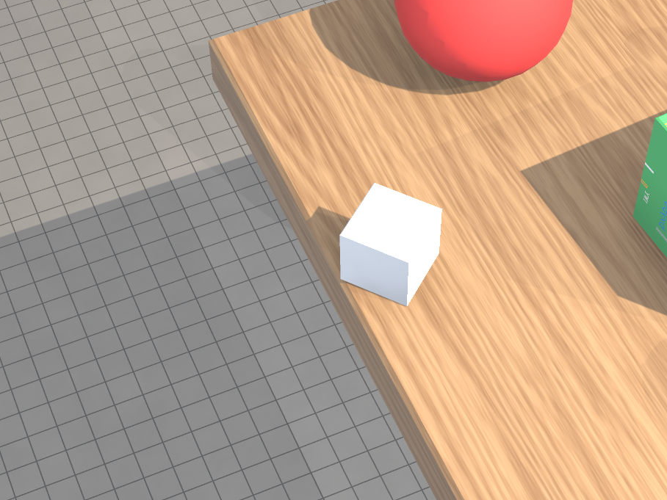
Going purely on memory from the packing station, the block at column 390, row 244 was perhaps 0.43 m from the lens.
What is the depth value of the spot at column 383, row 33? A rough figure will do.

0.71 m

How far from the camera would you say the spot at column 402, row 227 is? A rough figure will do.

0.6 m

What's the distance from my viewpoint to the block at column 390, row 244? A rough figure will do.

0.59 m

